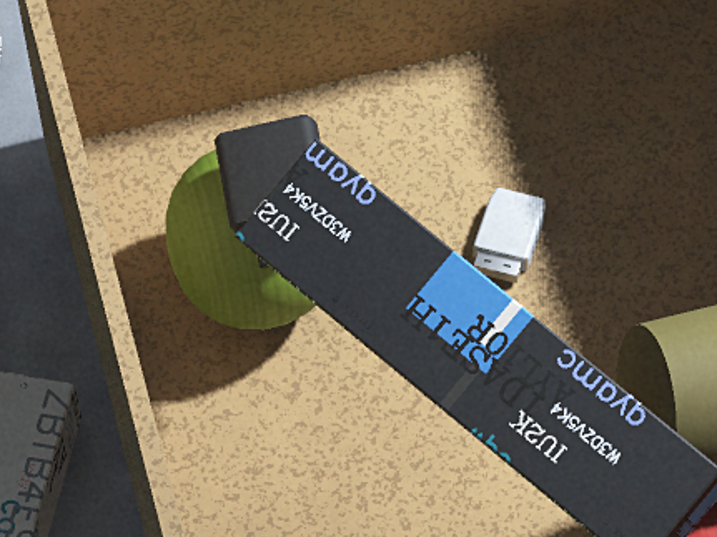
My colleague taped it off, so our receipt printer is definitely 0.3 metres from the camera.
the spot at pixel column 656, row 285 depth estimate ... 1.5 metres.
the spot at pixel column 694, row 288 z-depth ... 1.5 metres.
